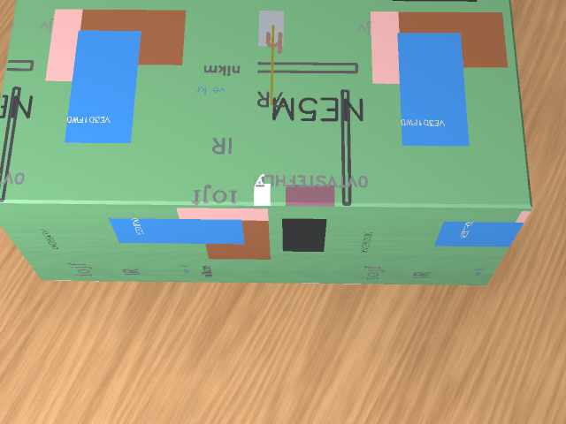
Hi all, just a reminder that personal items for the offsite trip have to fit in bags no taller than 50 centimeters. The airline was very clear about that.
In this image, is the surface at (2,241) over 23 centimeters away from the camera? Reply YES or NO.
YES
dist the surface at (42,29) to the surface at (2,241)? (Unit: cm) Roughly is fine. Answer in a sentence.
A string stretched from the surface at (42,29) to the surface at (2,241) would measure 9 centimeters.
